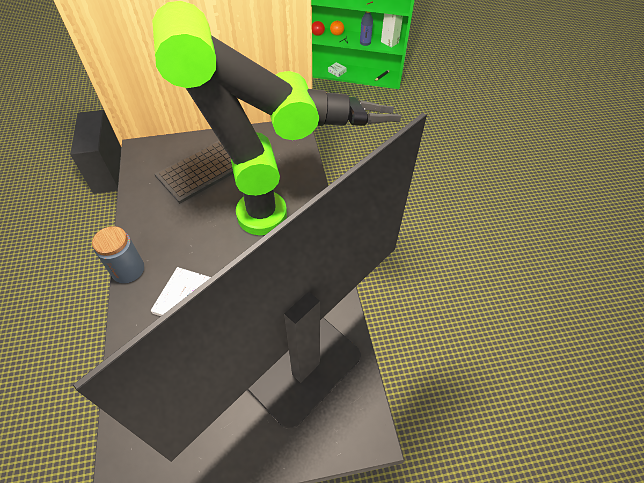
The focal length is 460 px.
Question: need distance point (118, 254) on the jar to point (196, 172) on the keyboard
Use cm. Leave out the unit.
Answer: 35.9

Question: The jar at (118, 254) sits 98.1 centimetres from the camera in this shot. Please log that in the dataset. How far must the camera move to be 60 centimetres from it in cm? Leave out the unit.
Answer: 38.1

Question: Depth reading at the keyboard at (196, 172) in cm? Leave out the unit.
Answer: 125.2

